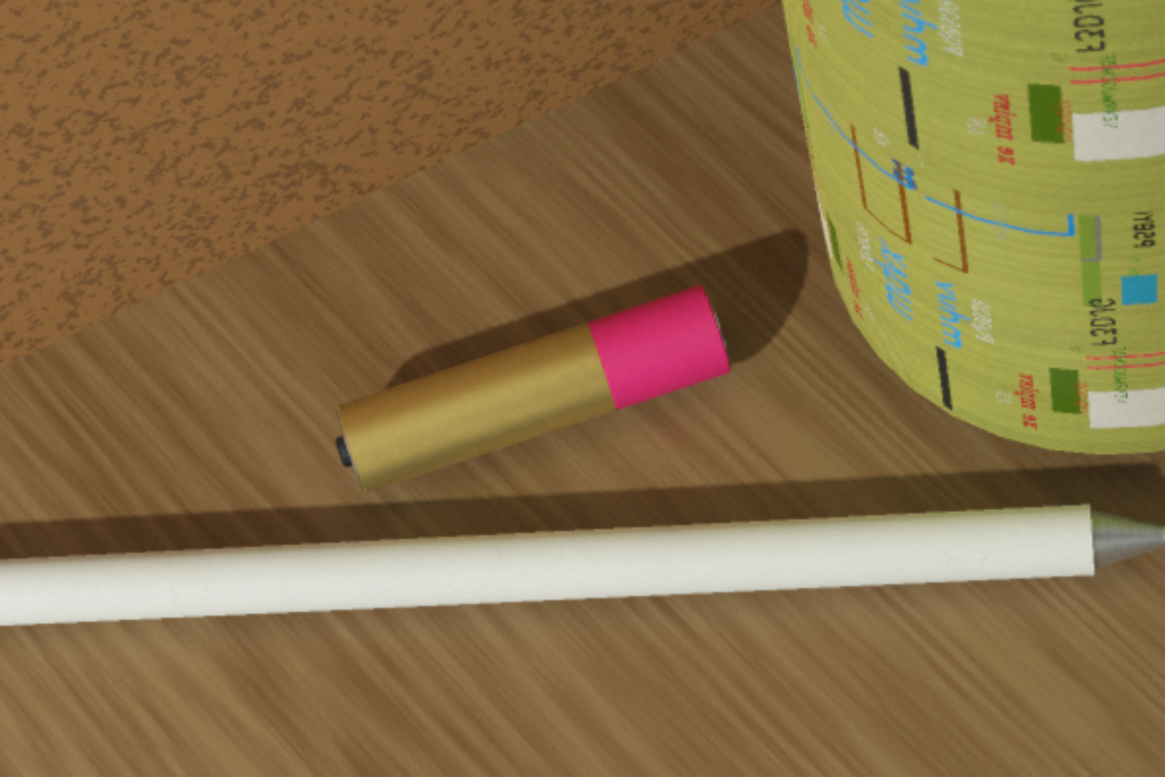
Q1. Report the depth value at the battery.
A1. Approximately 393 mm

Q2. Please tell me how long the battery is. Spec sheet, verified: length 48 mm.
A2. 48 mm

